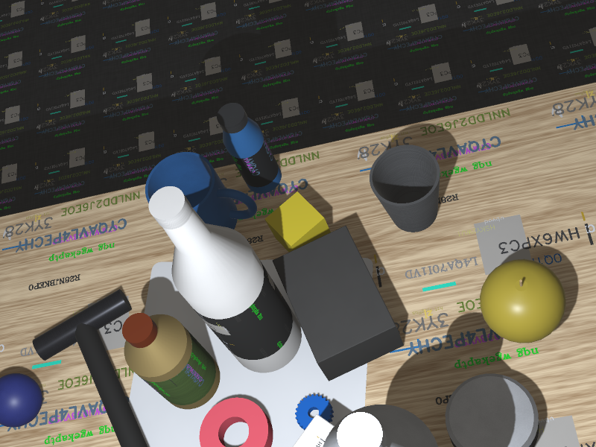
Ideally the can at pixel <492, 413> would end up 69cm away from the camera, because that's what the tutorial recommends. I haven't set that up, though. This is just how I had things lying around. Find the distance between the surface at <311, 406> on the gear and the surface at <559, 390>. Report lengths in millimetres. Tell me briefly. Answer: 242 mm
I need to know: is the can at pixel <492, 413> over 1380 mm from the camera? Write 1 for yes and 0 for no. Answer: 0
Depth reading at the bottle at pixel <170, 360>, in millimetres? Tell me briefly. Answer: 893 mm.
